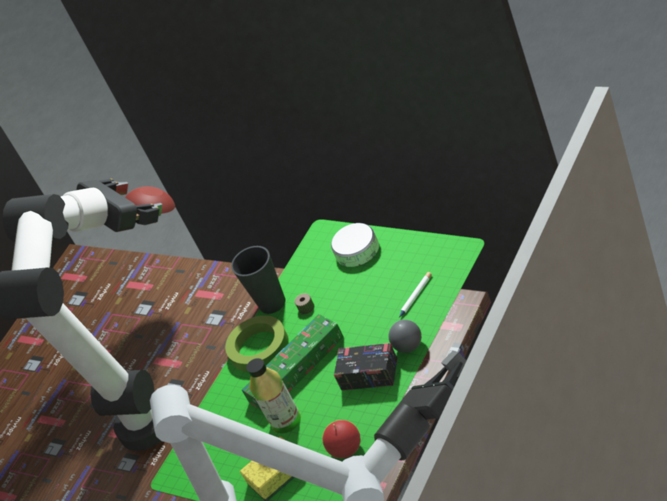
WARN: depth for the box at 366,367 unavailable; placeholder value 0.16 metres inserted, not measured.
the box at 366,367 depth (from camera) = 2.47 metres
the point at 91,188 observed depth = 2.57 metres
